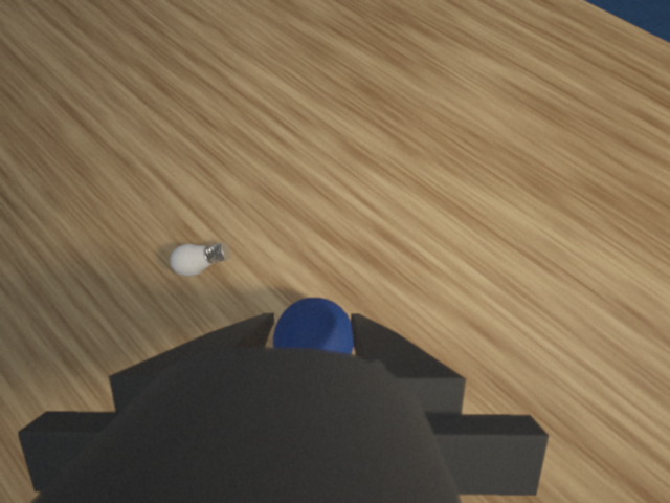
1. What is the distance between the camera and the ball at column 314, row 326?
about 4.6 in
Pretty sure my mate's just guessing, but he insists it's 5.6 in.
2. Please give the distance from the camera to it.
about 4.6 in
